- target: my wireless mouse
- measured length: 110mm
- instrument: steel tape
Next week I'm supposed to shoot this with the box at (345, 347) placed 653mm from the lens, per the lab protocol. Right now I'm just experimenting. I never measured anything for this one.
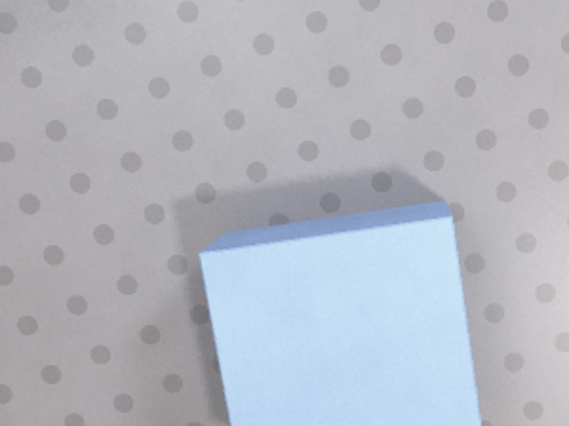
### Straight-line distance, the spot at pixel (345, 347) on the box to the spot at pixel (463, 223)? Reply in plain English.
~93mm

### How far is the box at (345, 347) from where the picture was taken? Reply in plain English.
I'd say 391mm.

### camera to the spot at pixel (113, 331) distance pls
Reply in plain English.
It's about 470mm away.

